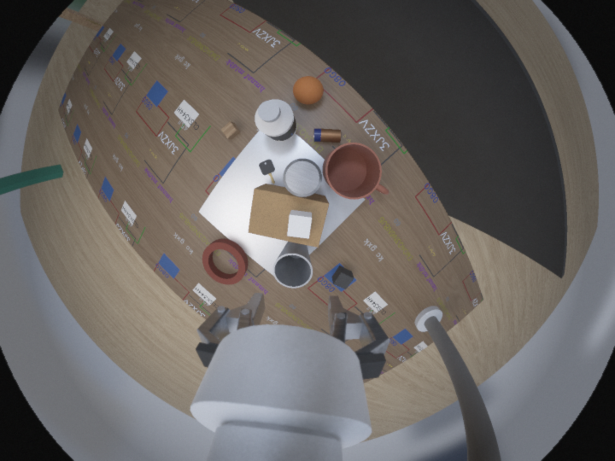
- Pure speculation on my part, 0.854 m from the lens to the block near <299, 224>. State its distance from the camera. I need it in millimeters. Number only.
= 298
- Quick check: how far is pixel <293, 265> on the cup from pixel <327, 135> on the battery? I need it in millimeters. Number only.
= 266
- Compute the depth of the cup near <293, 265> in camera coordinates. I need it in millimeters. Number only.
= 416
